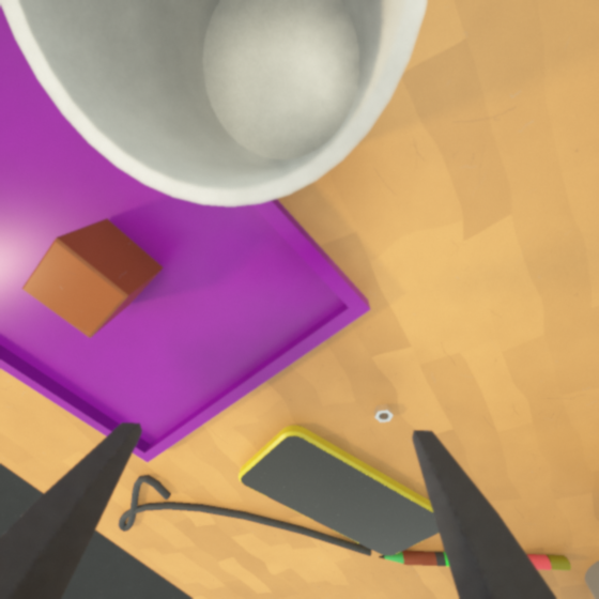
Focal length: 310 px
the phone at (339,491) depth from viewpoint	22.7 centimetres
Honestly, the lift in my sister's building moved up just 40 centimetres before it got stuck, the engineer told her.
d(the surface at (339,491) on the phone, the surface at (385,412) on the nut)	8.2 centimetres
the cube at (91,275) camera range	12.7 centimetres
